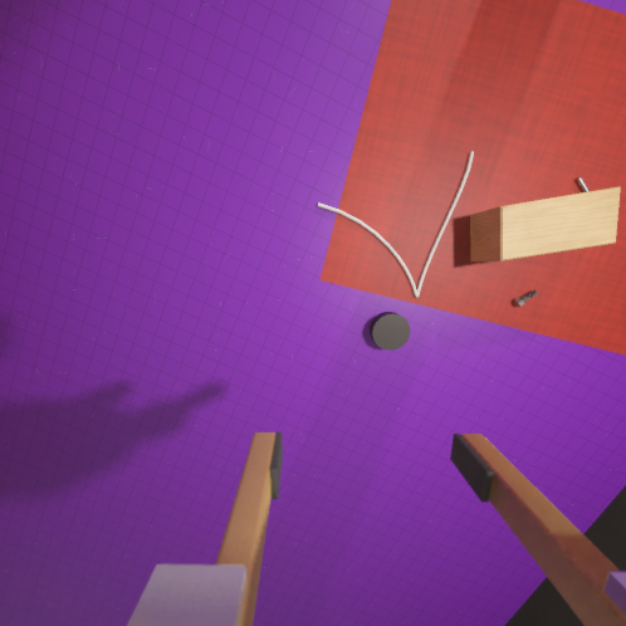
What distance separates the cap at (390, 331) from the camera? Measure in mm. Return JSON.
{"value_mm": 329}

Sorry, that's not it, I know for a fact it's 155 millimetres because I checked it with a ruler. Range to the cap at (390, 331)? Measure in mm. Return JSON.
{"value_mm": 155}

